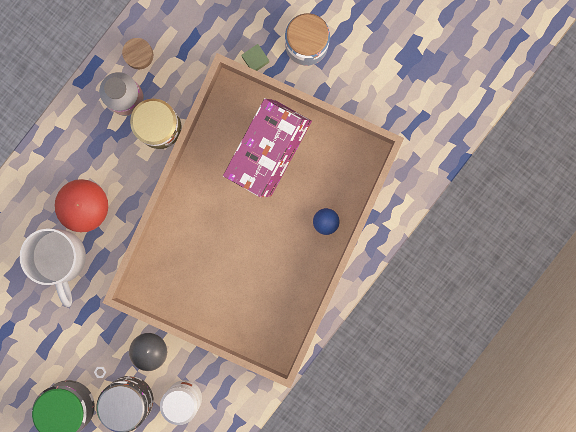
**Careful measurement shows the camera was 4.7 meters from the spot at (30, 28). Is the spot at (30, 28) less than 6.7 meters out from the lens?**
Yes

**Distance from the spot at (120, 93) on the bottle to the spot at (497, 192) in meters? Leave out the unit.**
1.8

